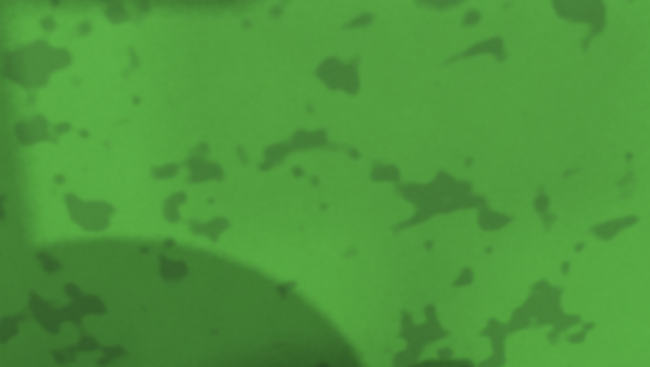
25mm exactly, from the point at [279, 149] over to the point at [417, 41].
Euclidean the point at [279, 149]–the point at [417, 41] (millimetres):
25
